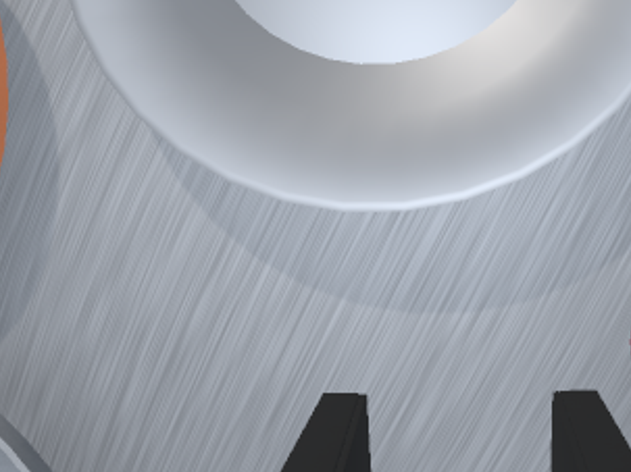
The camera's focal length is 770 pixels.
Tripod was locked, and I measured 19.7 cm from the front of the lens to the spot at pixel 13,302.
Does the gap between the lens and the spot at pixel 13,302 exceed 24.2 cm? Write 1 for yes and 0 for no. 0
